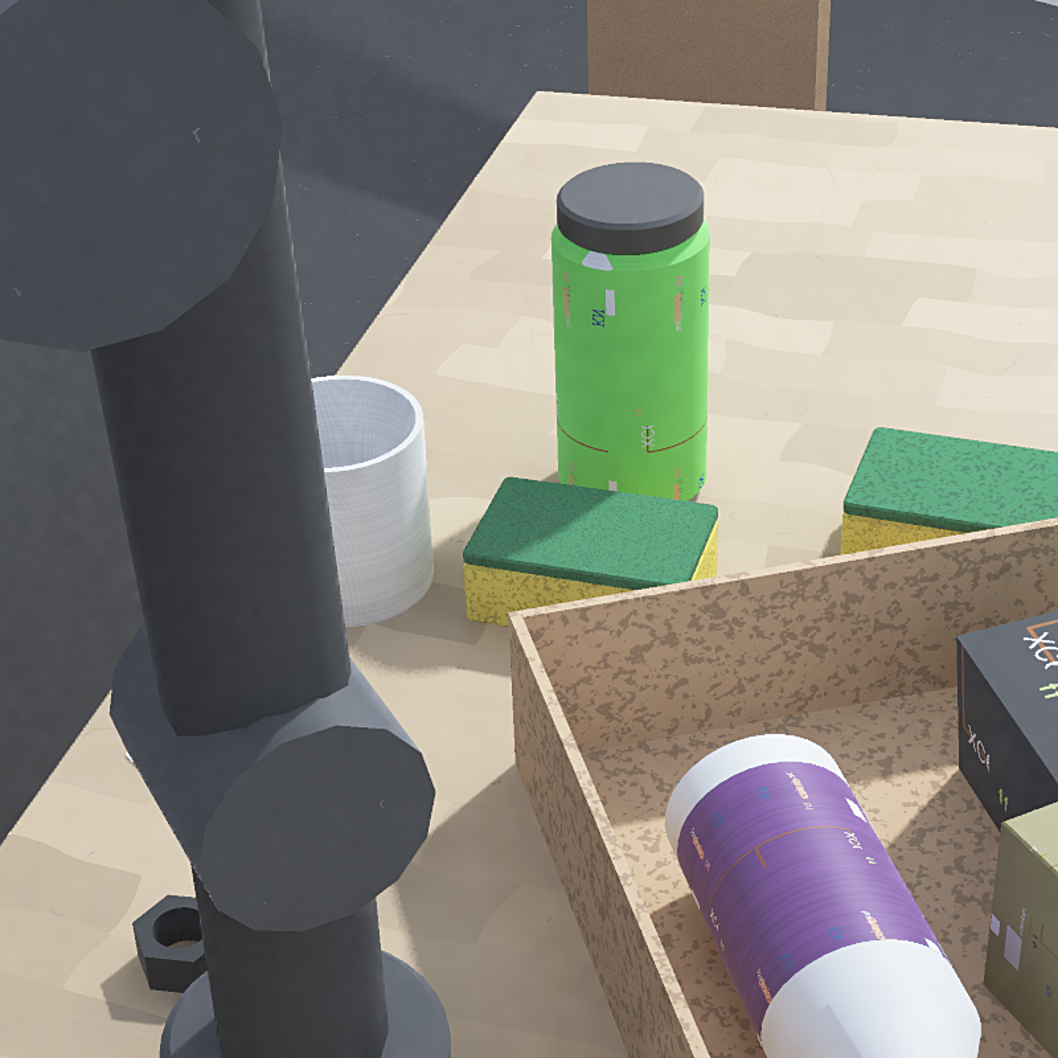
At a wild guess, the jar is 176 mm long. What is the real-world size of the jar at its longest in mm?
146 millimeters.
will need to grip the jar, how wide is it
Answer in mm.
Something like 66 millimeters.
